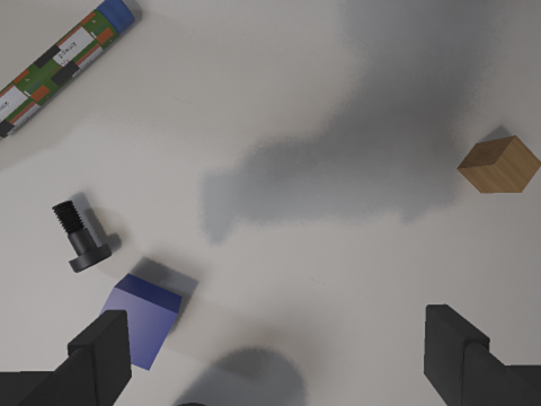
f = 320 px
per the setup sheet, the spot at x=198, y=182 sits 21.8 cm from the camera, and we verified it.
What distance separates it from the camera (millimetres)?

218

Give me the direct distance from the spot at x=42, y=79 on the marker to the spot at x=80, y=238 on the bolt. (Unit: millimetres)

94

